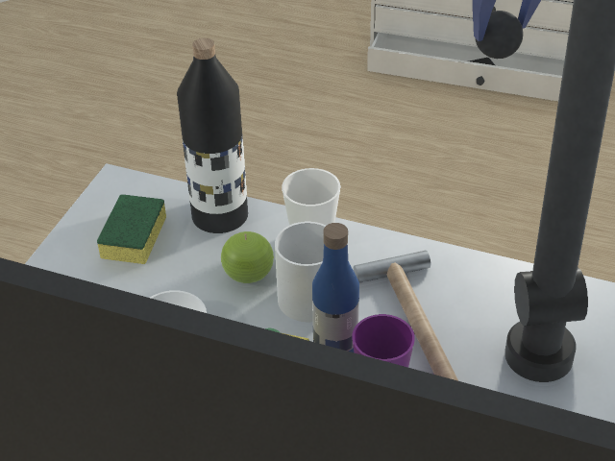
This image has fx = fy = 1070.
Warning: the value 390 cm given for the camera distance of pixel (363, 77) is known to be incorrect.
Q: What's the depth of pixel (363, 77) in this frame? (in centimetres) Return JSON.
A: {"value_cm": 353.1}
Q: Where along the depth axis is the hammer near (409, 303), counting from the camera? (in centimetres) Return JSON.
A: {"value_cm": 149.1}
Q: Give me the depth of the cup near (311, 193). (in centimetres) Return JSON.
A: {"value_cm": 161}
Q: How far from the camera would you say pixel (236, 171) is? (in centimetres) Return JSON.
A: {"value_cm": 157.9}
